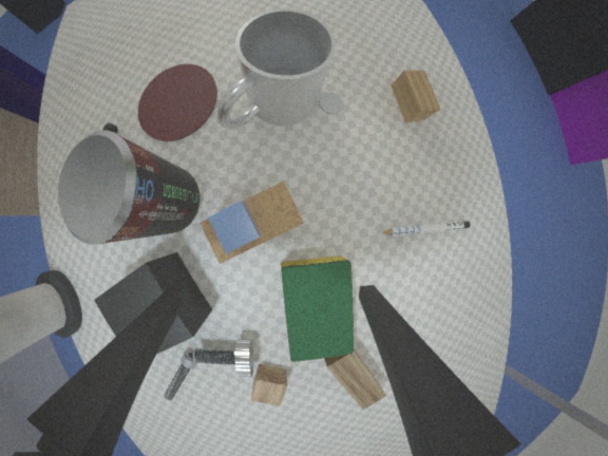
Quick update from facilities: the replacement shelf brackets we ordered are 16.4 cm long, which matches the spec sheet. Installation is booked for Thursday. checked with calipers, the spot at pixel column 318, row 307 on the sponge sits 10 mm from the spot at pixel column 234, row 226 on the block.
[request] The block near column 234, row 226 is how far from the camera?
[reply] About 16.1 cm.
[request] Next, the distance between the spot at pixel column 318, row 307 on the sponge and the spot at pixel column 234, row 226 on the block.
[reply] I think there's been a mix-up: it looks like 10 cm, not 10 mm.
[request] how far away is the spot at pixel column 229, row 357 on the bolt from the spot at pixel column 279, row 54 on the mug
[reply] About 29.5 cm.
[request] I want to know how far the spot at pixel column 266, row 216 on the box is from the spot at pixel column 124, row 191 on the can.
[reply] About 10.2 cm.
